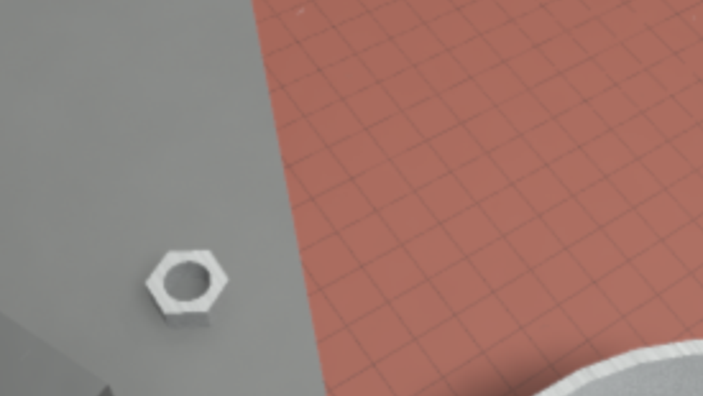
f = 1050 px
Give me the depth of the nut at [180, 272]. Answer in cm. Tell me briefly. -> Approximately 26 cm.
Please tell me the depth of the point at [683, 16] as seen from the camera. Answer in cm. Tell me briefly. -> Roughly 31.6 cm from the viewpoint.
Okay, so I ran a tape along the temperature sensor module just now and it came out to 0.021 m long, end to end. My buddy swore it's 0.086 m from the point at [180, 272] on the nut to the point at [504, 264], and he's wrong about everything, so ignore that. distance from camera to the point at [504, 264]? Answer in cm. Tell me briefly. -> Approximately 26.7 cm.
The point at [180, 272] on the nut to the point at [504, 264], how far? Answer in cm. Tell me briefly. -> Straight line: 7.9 cm.
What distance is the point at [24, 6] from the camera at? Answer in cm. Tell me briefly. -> Looks like 31 cm.
